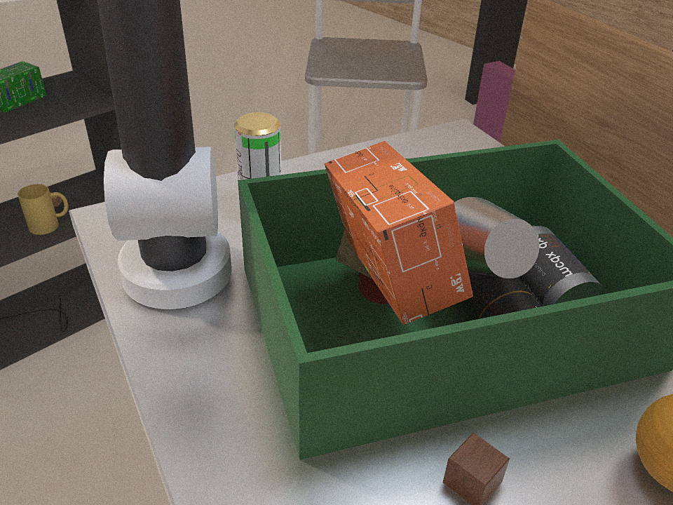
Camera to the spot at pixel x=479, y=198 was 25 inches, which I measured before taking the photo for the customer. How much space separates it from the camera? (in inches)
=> 25 inches
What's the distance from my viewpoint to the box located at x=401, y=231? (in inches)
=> ~19.1 inches
